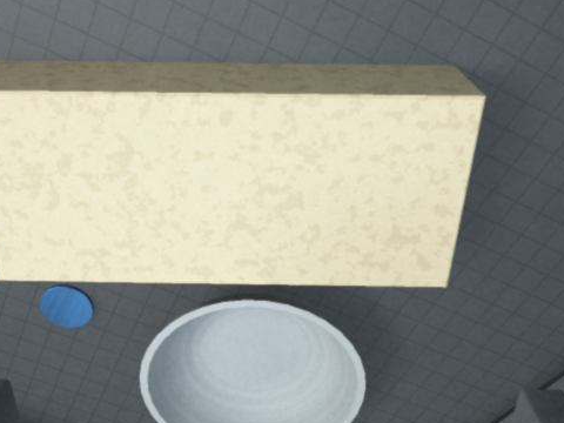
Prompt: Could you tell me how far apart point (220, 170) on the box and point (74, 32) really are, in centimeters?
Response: 6.8 cm

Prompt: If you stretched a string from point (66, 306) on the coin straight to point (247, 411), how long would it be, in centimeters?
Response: 9.3 cm

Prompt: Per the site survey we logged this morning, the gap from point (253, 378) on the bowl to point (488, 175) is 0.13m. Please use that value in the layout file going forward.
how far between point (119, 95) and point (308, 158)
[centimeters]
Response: 5.5 cm

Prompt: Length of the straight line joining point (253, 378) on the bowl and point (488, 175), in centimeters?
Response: 13 cm

